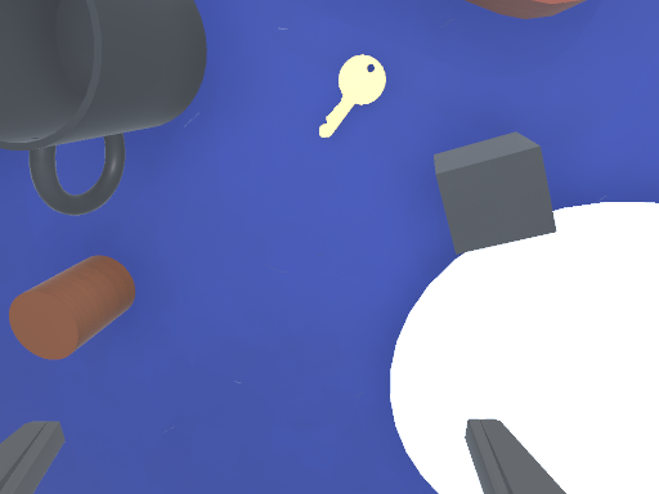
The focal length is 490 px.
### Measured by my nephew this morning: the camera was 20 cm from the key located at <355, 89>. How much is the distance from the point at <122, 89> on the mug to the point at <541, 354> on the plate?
20.2 cm.

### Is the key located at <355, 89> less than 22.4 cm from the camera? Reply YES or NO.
YES.

